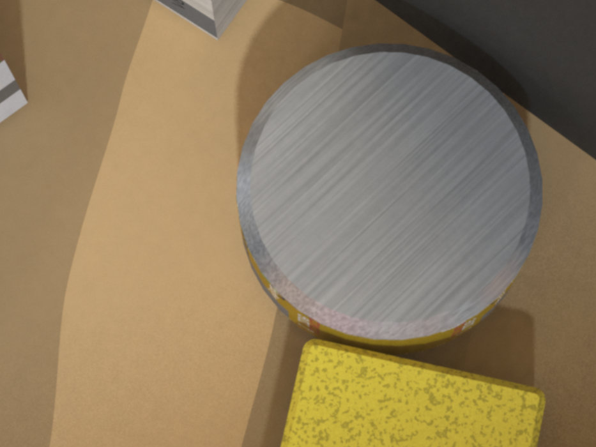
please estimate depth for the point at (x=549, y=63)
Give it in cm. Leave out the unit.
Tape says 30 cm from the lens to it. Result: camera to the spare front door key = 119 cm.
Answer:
30
